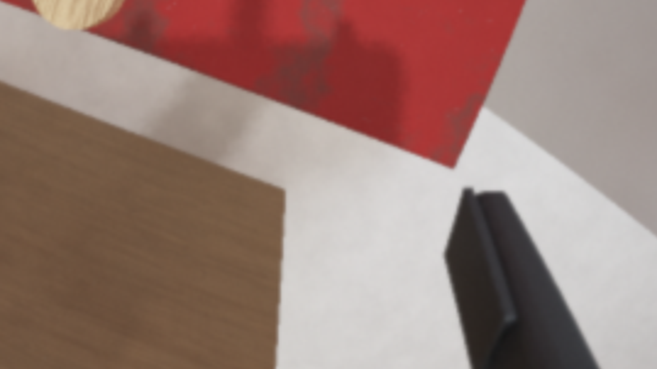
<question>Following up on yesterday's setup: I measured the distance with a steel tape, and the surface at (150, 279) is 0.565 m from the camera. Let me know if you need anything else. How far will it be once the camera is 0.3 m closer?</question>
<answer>0.265 m.</answer>
